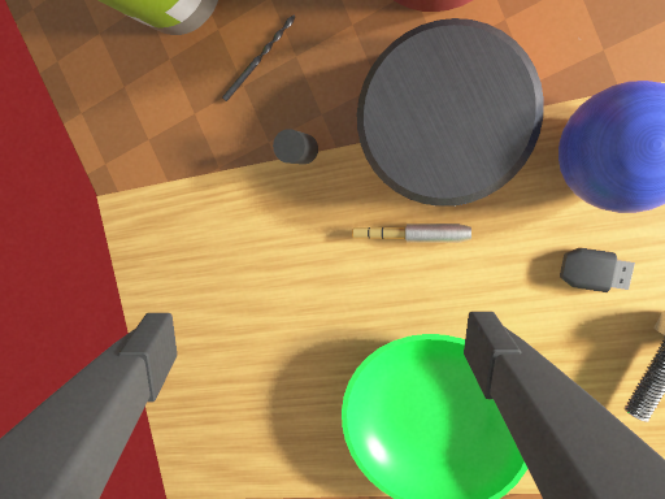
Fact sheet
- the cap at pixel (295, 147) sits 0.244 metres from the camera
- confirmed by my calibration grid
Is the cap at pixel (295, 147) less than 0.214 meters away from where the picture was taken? No.
